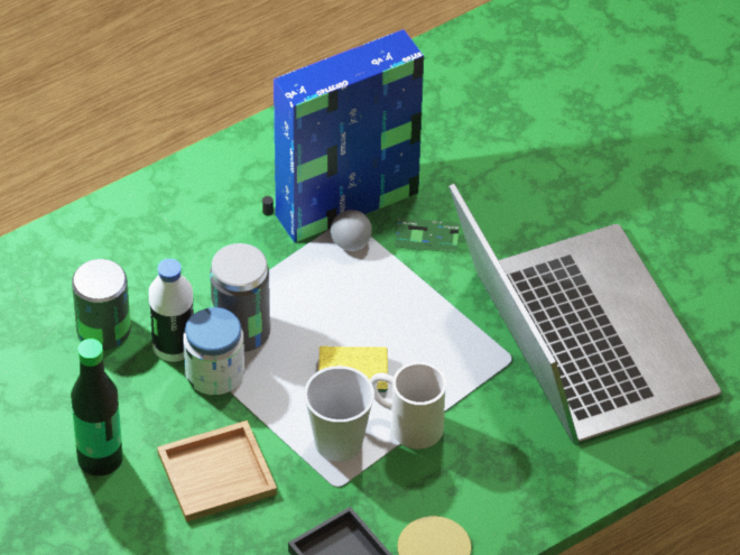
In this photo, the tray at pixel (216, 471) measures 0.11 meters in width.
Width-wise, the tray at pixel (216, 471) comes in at 0.11 meters.
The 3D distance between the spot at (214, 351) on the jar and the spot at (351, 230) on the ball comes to 0.27 meters.
